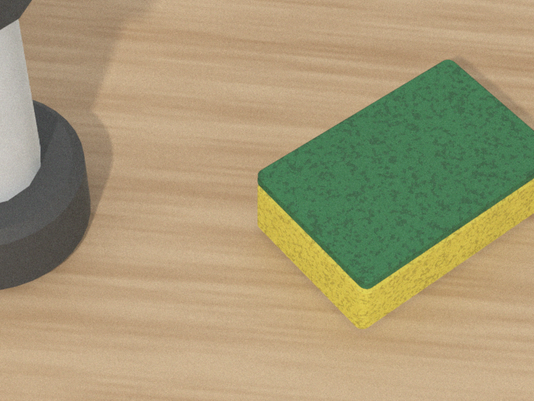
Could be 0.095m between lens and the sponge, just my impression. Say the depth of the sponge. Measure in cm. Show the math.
Real size ≈ 7.1 cm
Opposite edges: (355, 113), (459, 264)
Size in pixels = √((459 − 355)² + (264 − 113)²) = 183 px
Focal length ≈ 1490 px
Depth = focal length × real size ÷ size in pixels = 1490 × 7.1 ÷ 183 = 57.8 cm
